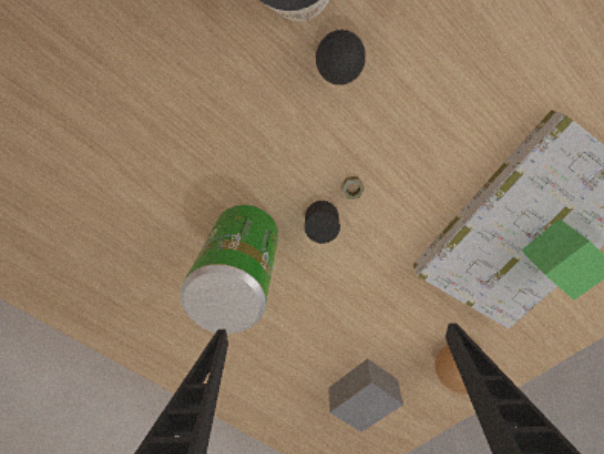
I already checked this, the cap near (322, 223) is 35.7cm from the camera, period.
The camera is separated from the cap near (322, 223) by 35.7cm.
